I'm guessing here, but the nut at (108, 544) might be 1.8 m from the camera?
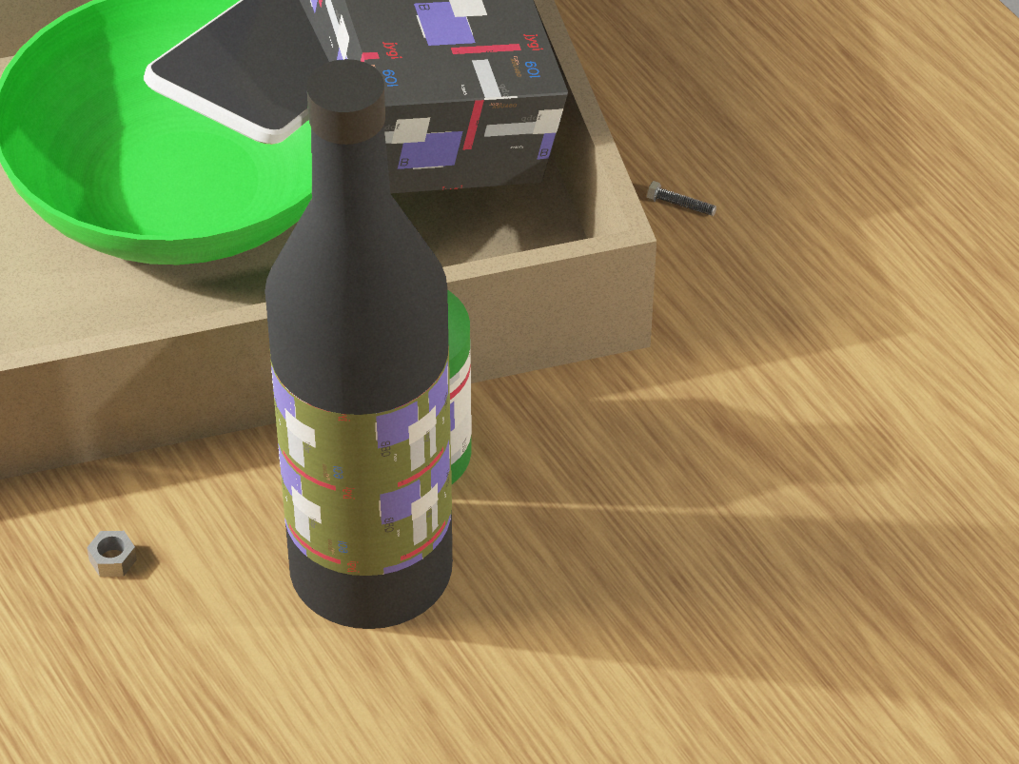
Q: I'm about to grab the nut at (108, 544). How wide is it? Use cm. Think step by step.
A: Distance from the camera ~ 135.5 cm
Opposite edges: (88, 553), (135, 553)
Span in pixels = 135 - 88 = 47 px
Focal length ~ 2930 px
Real span = distance from the camera * span in pixels / focal length = 135.5 * 47 / 2930 = 2.2 cm
